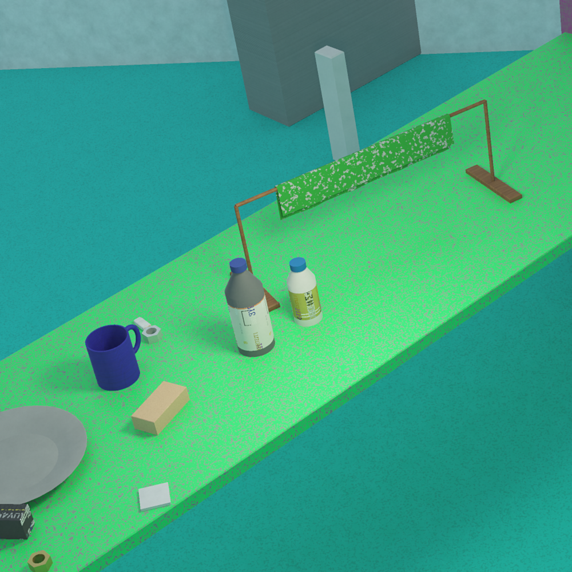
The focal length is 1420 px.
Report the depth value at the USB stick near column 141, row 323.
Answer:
2.72 m
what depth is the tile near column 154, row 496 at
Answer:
2.32 m
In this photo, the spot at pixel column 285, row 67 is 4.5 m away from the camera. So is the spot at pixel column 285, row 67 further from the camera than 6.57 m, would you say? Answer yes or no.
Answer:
no
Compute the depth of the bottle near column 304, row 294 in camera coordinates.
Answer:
2.6 m
